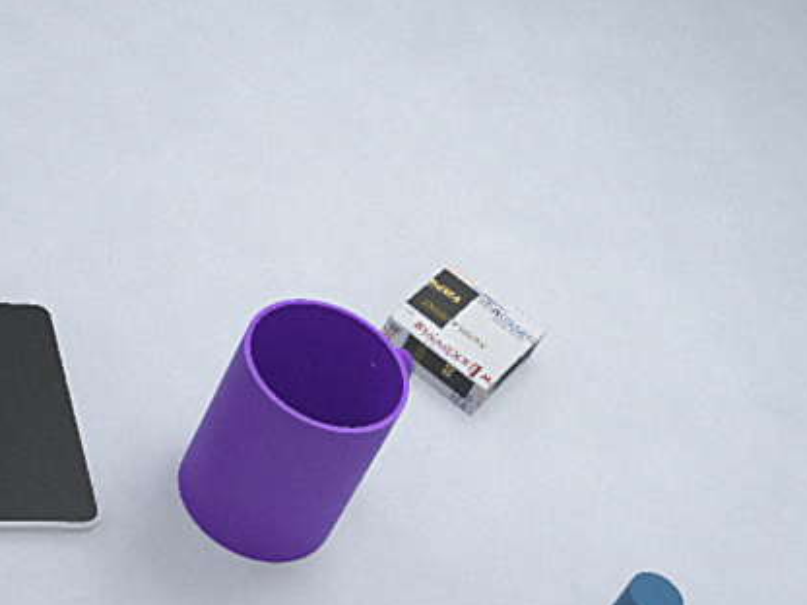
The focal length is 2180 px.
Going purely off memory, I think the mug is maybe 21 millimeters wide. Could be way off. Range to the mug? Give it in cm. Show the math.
True span ≈ 8.6 cm
Endpoints: (216, 394), (367, 469)
Span in pixels = √((367 - 216)² + (469 - 394)²) = 169 px
Depth = focal length · true span / span in pixels = 2180 · 8.6 / 169 = 110.9 cm
